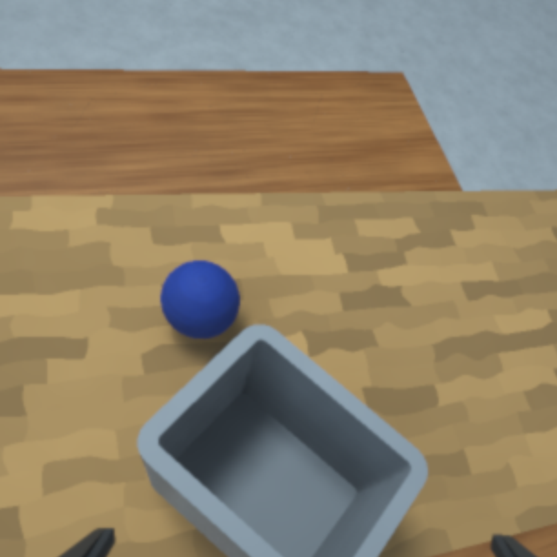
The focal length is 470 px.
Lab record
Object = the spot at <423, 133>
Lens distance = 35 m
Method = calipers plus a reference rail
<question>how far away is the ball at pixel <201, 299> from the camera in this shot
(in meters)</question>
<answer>I'd estimate 0.227 m.</answer>
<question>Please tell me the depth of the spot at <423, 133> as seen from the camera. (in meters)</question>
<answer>35 m can't be right. It looks like about 0.387 m.</answer>
